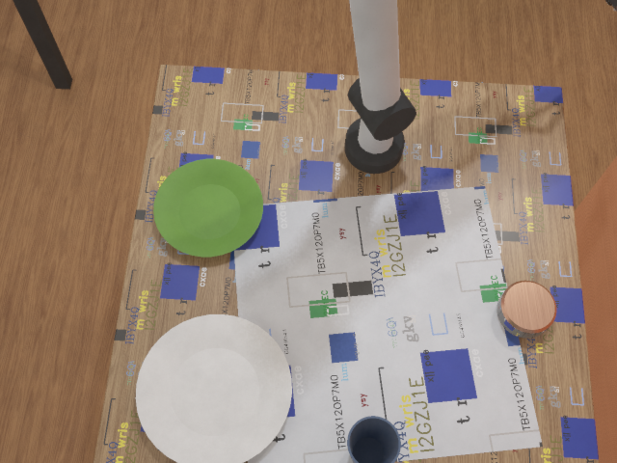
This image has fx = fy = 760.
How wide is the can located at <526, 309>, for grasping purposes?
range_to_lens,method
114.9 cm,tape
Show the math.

Depth = 114.9 cm (as stated)
Edges: (506, 289), (546, 329)
Size in the image = √((546 - 506)² + (329 - 289)²) = 57 px
True size = depth · size in the image / focal length = 114.9 · 57 / 760 = 8.6 cm
